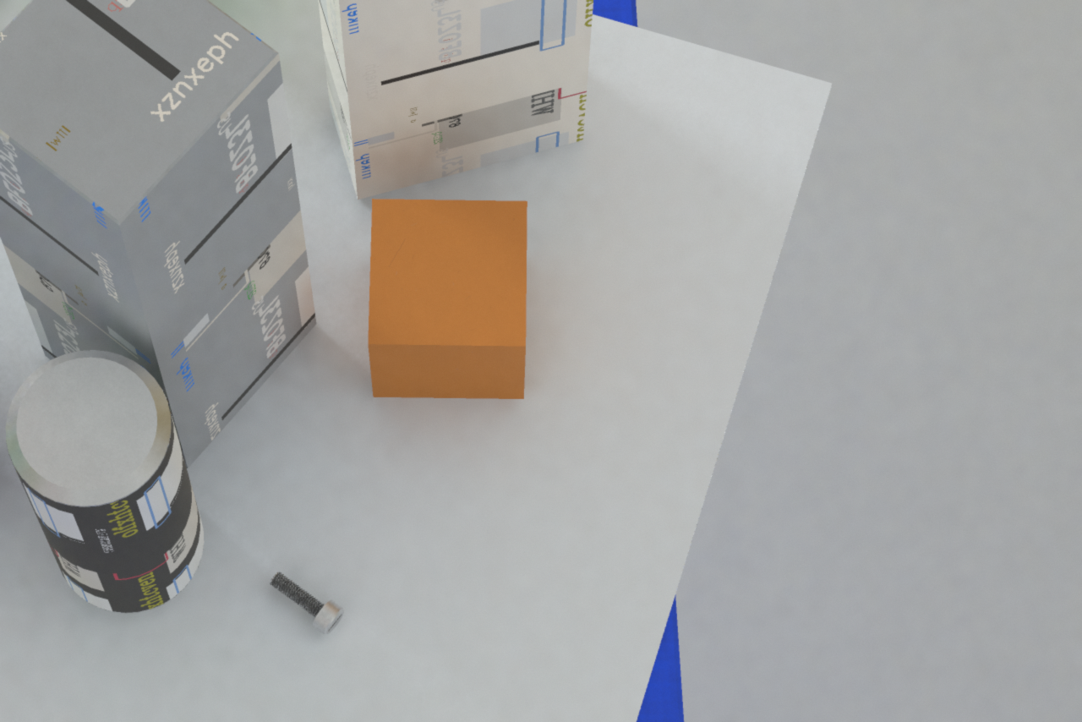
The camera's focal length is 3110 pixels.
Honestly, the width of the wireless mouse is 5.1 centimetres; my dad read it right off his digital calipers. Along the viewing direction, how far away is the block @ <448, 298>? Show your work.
Real size: about 5.5 cm
Opposite edges: (369, 297), (525, 300)
Size in the image = sqrt((525 - 369)^2 + (300 - 297)^2) = 156 px
Distance from the camera = focal length * real size / size in the image = 3110 * 5.5 / 156 = 109.6 cm
